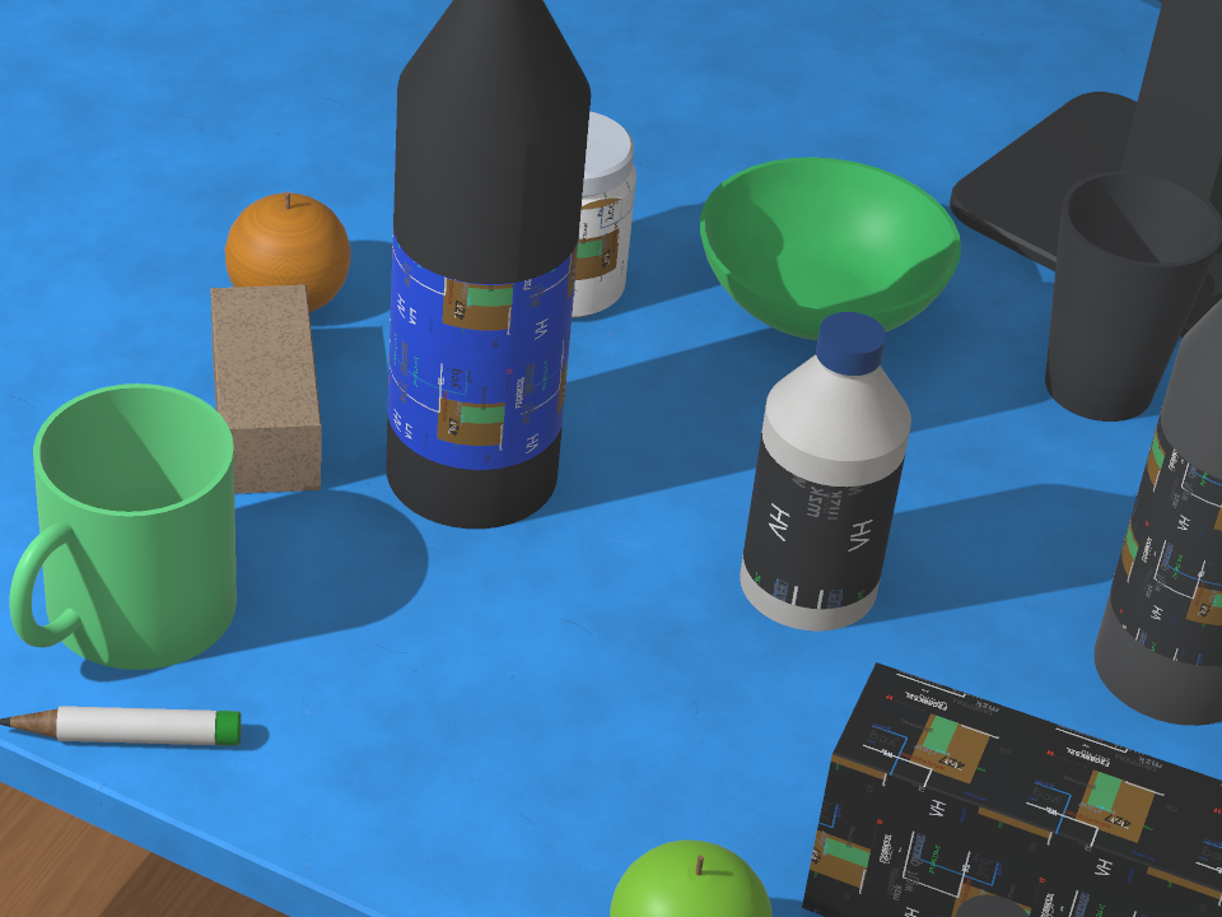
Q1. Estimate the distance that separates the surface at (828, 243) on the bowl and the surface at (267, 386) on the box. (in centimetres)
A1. 36

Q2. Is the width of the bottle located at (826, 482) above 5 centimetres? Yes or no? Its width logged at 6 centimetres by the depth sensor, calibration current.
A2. yes

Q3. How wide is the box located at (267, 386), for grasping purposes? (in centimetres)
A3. 5

